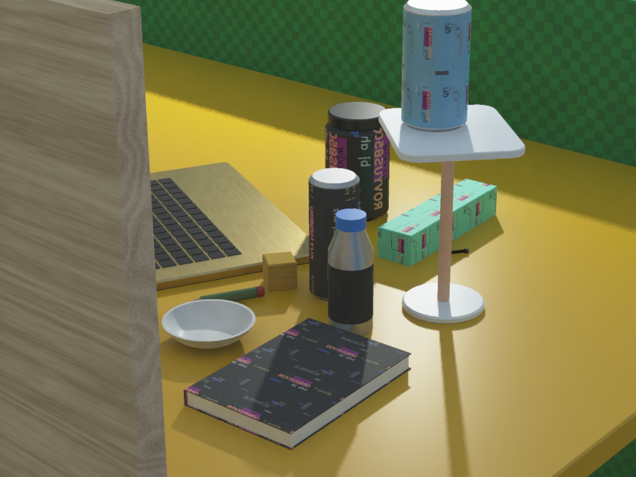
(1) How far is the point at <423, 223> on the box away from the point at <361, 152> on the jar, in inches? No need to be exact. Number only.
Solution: 5
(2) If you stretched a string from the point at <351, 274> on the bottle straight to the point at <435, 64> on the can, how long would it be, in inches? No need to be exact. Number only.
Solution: 9
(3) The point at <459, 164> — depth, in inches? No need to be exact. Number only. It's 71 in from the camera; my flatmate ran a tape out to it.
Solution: 71
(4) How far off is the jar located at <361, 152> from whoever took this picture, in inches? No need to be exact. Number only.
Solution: 62
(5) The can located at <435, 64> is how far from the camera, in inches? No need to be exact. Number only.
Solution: 51
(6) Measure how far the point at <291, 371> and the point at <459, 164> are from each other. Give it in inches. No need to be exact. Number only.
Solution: 25
